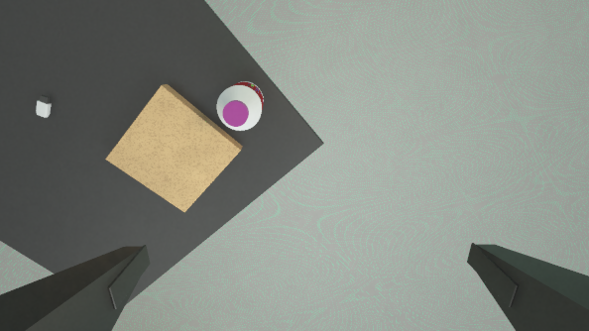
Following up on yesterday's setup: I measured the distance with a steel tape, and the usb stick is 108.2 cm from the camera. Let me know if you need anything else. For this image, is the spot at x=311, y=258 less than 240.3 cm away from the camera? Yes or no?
yes
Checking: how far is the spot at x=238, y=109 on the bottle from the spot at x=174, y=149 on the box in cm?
18.5 cm
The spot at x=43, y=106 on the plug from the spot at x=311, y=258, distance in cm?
155.8 cm
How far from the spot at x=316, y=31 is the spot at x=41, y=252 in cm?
123.8 cm
